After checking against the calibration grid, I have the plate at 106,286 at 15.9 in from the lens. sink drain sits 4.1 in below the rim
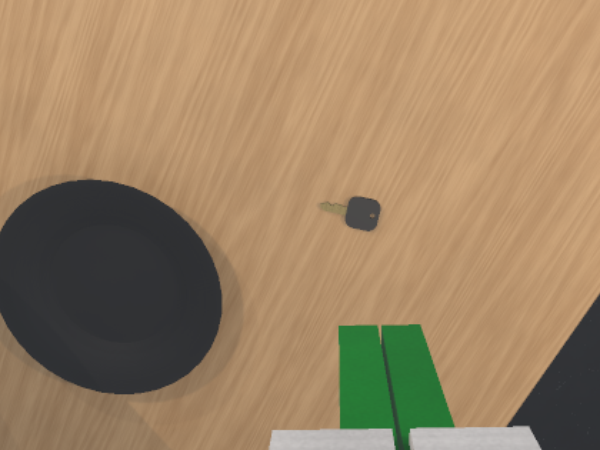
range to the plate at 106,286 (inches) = 15.9
